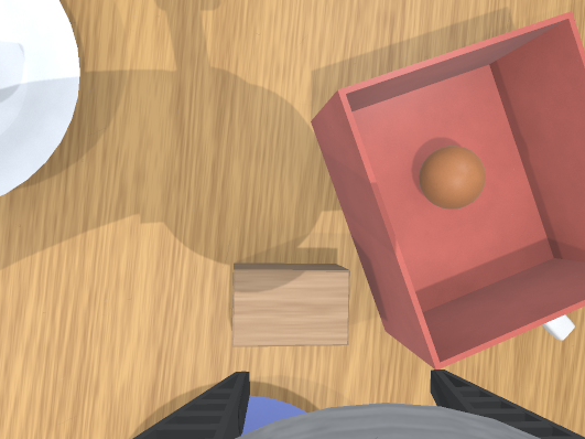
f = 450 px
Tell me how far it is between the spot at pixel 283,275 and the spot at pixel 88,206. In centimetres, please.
They're about 13.8cm apart.
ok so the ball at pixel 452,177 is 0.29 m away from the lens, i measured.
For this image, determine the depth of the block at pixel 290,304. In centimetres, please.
28.2cm.
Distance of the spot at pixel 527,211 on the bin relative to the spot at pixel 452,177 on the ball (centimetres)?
It comes to 9.3cm.
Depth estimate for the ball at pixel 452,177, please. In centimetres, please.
29cm, going by the figure you gave.
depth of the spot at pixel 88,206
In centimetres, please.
The camera is 30.3cm from the spot at pixel 88,206.
